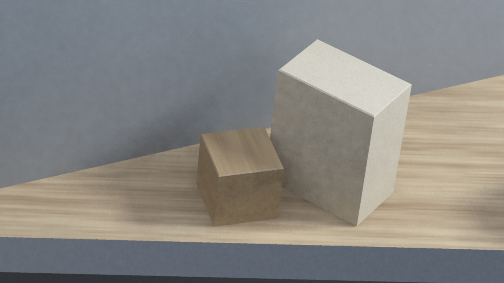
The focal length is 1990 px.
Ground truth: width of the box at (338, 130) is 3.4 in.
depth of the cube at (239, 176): 46.4 in
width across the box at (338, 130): 3.4 in
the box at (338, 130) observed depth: 46.5 in
